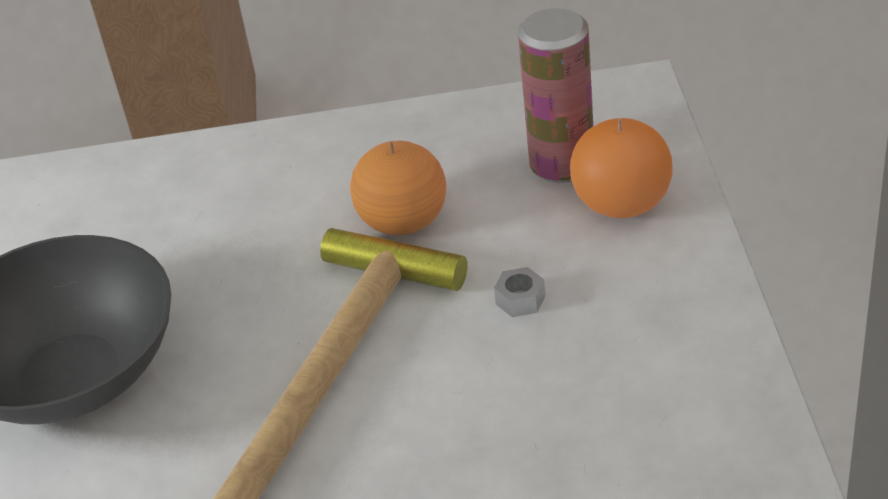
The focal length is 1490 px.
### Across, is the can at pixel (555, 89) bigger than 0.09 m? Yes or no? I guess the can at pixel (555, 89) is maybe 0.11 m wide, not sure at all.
No.

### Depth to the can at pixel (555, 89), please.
1.12 m.

